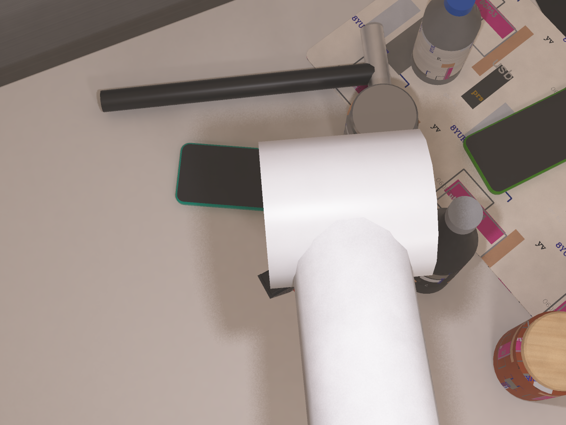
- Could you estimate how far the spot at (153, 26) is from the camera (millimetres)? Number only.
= 1360
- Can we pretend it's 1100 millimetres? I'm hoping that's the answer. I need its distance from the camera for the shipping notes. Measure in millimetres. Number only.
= 1360
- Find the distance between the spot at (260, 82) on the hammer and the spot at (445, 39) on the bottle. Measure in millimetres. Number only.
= 213
